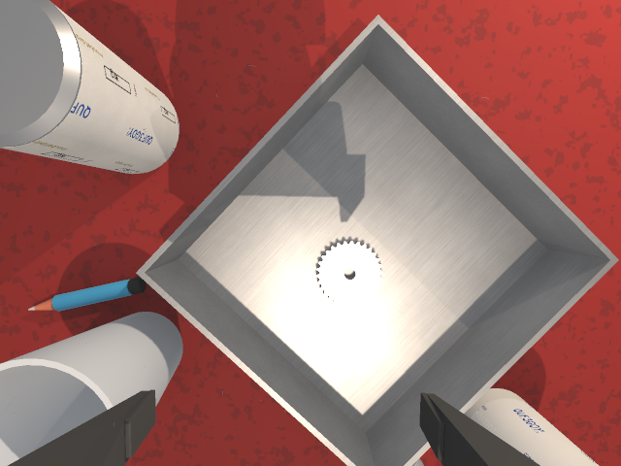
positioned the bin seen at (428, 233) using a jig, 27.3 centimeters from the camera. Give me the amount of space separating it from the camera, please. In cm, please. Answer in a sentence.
That's 27.3 centimeters.
